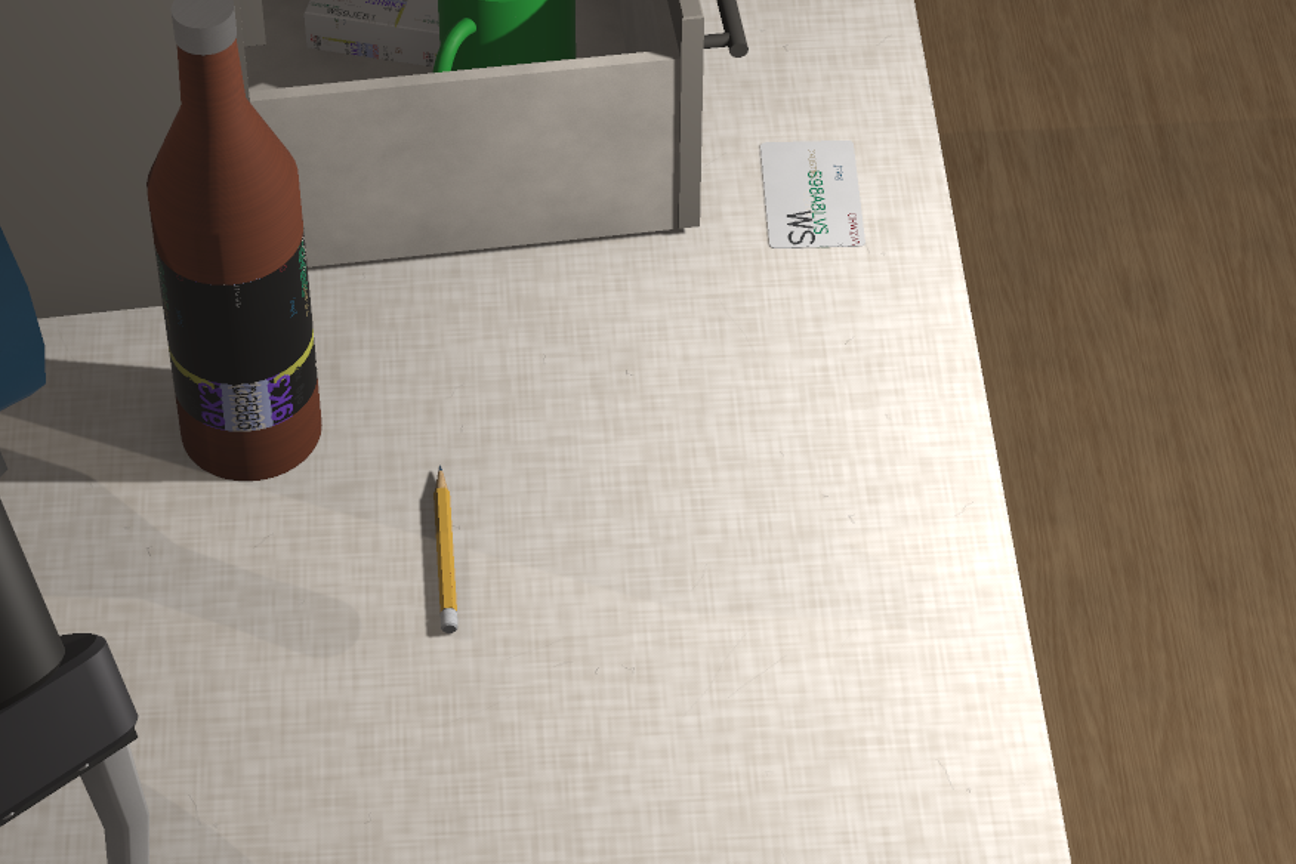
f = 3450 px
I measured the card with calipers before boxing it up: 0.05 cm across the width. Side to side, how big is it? Roughly 0.05 m. The 0.05 cm figure must have the wrong number or unit.
